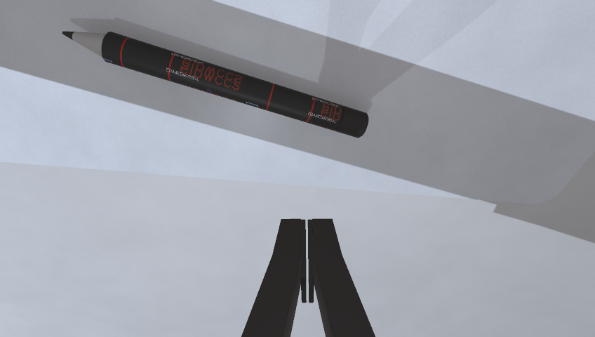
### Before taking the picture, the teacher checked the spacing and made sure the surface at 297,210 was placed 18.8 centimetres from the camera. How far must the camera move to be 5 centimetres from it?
13.8 centimetres

